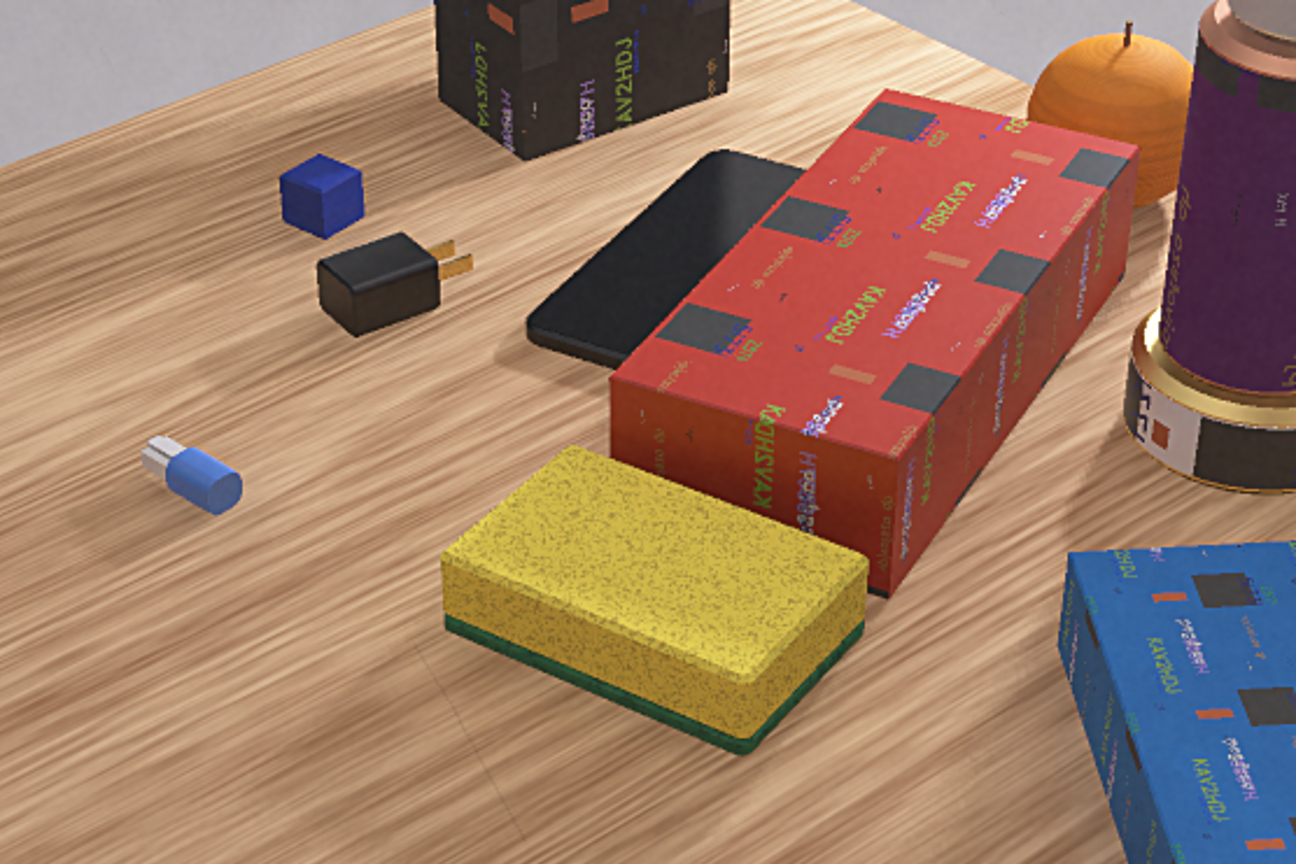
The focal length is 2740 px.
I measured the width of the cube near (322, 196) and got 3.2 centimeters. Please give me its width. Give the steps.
Actual size = 3.2 cm (as stated)
No estimate is needed, so the answer is 3.2 cm.
